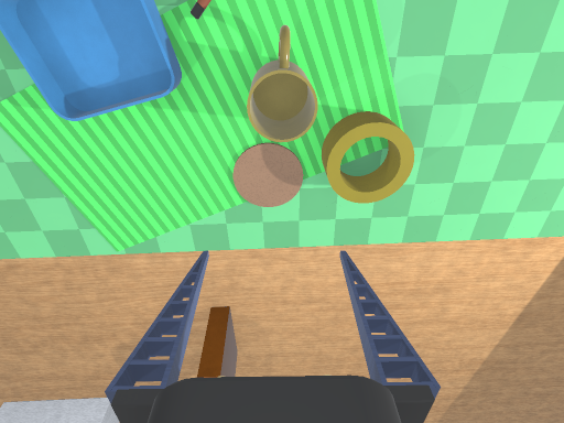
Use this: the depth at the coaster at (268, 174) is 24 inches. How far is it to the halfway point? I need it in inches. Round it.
12 inches
